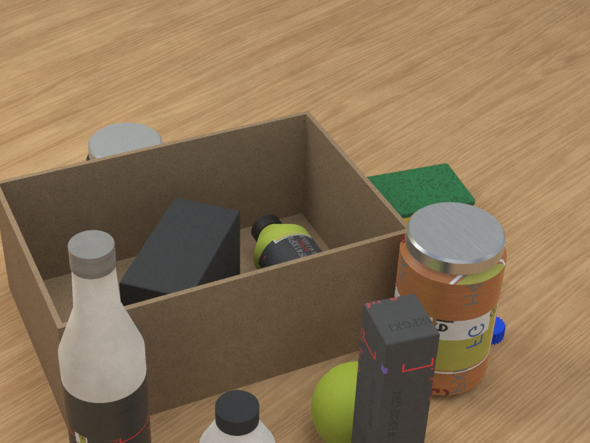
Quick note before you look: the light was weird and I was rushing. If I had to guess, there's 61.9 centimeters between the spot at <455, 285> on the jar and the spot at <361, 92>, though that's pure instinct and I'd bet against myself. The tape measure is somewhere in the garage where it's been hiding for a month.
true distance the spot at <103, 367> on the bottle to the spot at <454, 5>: 91.6 centimeters
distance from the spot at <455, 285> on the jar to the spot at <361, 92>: 50.9 centimeters
